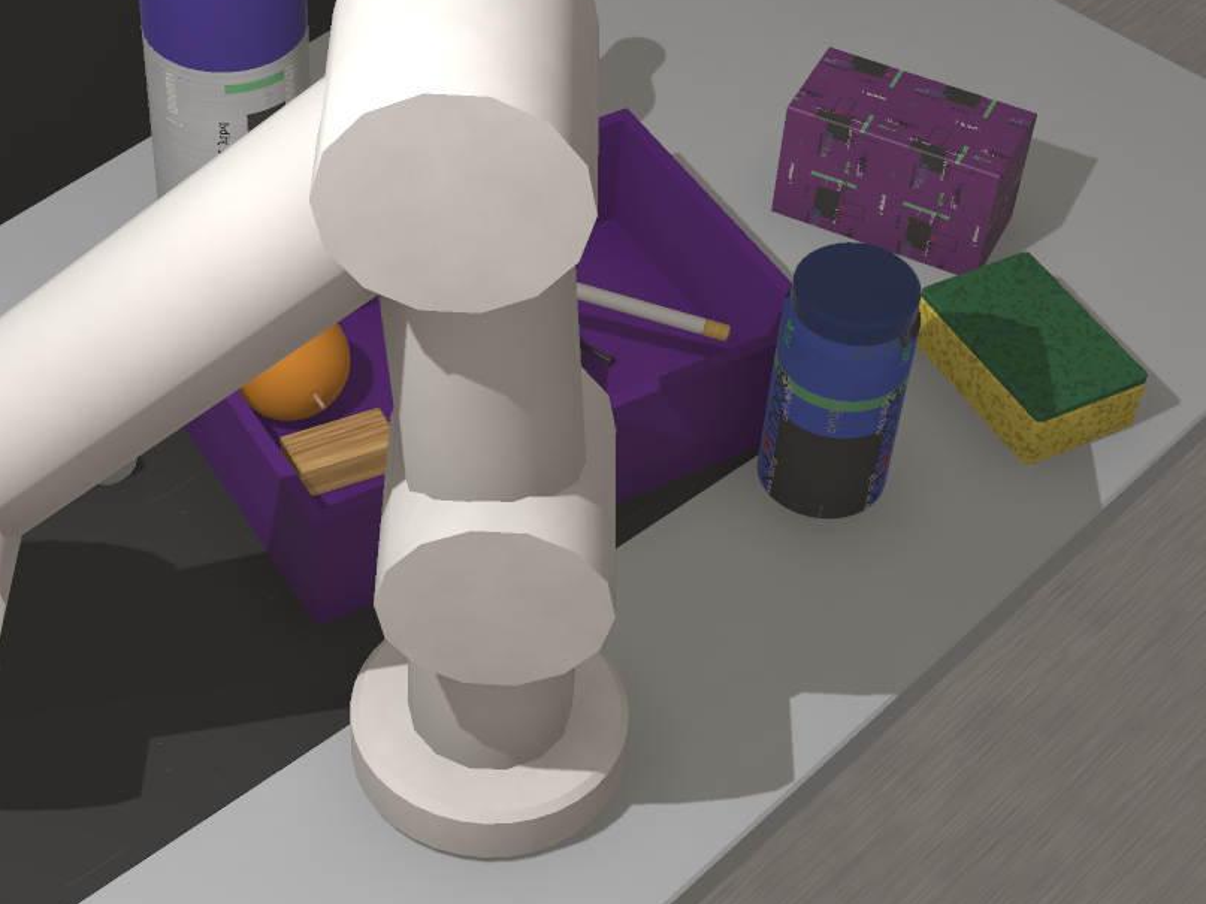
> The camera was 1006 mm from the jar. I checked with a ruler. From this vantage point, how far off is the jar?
It's 1006 mm.
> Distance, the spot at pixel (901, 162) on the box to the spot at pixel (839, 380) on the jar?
192 mm
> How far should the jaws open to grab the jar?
56 mm wide.
